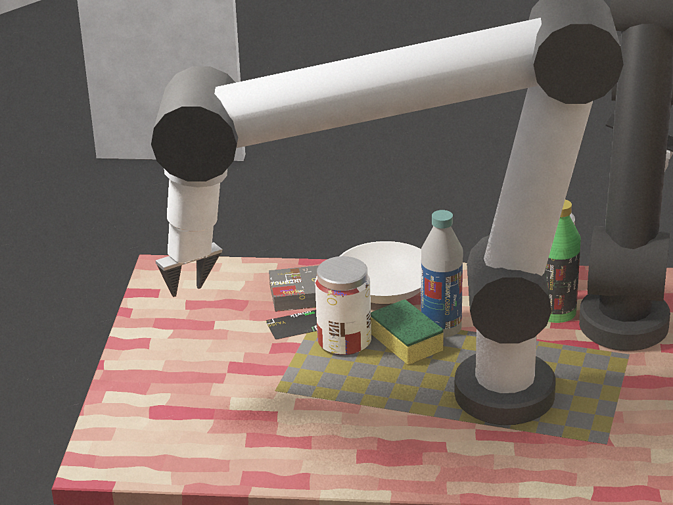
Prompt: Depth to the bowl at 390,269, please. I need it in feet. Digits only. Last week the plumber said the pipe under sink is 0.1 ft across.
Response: 8.2

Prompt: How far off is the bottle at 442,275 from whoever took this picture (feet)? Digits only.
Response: 7.5

